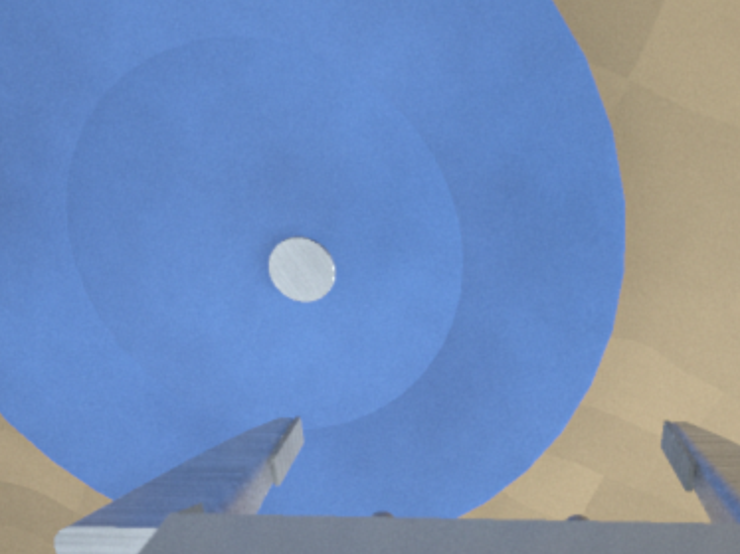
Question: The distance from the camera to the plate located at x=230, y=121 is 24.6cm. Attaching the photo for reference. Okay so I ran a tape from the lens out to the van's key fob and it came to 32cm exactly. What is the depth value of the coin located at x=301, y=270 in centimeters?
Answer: 25.6

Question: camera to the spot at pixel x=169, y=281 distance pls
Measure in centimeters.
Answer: 27.7

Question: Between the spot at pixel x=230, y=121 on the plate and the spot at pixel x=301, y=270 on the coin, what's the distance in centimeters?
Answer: 7

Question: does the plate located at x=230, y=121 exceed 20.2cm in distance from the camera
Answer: yes

